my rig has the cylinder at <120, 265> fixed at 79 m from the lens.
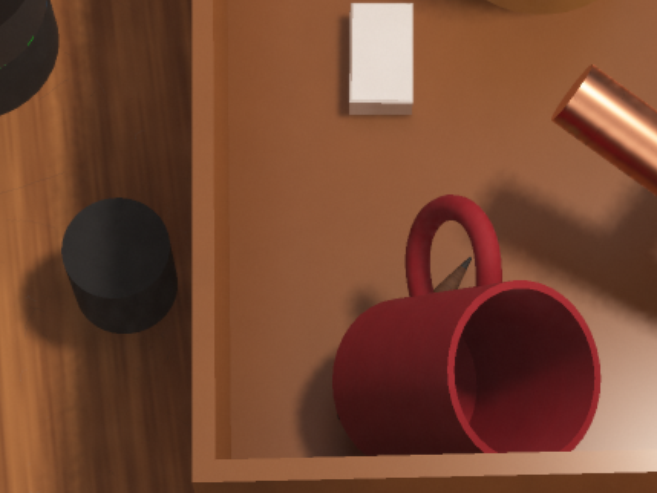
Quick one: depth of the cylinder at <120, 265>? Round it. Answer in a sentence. I think there's been a mix-up: it looks like 79 centimeters, not 79 m.
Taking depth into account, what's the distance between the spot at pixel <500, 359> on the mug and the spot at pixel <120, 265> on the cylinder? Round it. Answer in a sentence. I get 16 centimeters.
